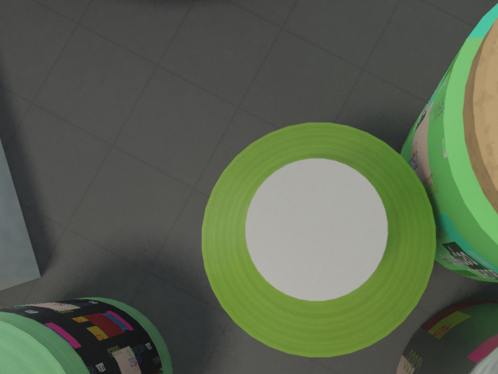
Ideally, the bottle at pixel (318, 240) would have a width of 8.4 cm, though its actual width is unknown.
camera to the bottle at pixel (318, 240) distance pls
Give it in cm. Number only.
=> 13.7
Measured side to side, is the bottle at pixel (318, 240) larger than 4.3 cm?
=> yes
